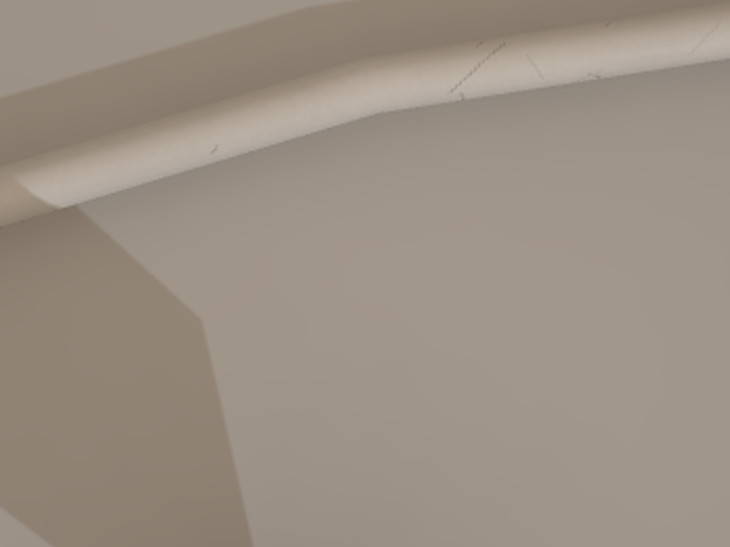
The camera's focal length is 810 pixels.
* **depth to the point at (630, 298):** 99 mm
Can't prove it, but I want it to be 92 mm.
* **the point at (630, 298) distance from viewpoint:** 99 mm
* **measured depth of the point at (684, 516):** 99 mm
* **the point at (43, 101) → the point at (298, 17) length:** 32 mm
